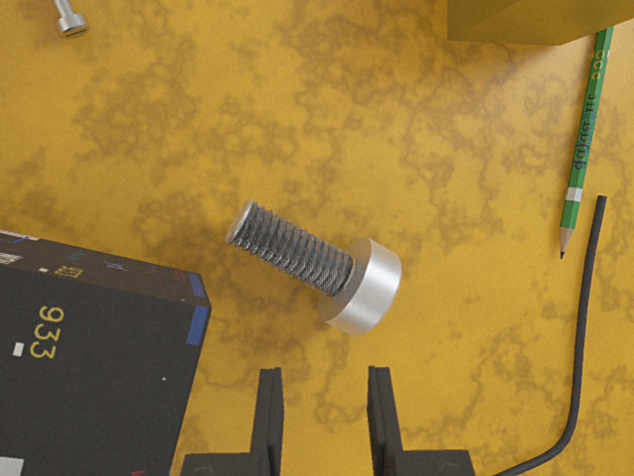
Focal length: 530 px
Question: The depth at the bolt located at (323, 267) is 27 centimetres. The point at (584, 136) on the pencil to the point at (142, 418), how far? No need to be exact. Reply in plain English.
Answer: Measured in 3D, the distance from the point at (584, 136) on the pencil to the point at (142, 418) is 31 centimetres.

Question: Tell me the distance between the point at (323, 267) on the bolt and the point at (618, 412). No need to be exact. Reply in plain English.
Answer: From the point at (323, 267) on the bolt to the point at (618, 412) it is 26 centimetres.

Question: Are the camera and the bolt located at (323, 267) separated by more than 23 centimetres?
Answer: yes

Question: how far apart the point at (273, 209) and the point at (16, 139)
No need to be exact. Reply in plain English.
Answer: The straight-line distance between the point at (273, 209) and the point at (16, 139) is 13 centimetres.

